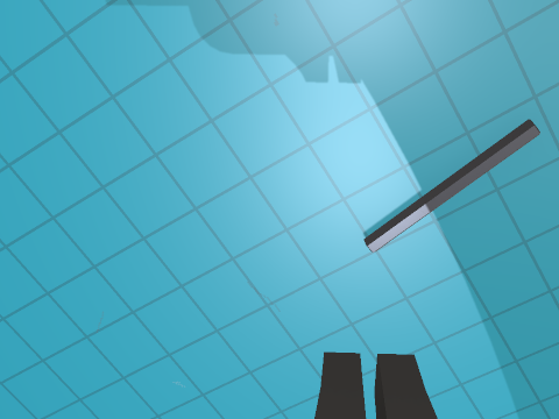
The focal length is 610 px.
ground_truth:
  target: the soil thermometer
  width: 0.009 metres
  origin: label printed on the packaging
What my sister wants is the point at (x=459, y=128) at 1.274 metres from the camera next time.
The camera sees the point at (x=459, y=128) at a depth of 0.201 metres.
